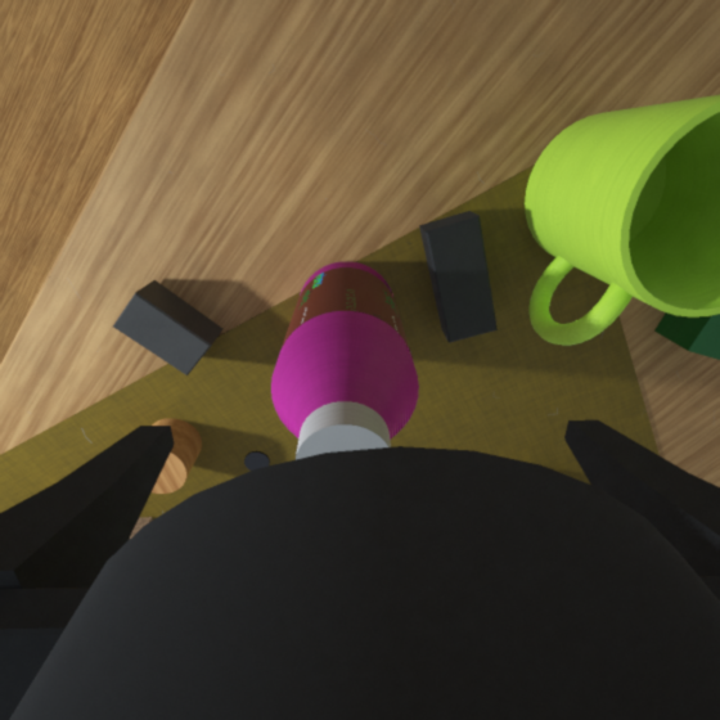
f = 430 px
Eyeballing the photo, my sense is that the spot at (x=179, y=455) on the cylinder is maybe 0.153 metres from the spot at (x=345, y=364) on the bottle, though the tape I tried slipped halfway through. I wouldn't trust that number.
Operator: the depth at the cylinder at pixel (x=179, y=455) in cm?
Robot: The range from the camera to the cylinder at pixel (x=179, y=455) is 27.1 centimeters.
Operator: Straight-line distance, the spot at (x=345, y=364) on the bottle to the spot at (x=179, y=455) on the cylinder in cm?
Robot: The straight-line distance between the spot at (x=345, y=364) on the bottle and the spot at (x=179, y=455) on the cylinder is 17.3 centimeters.
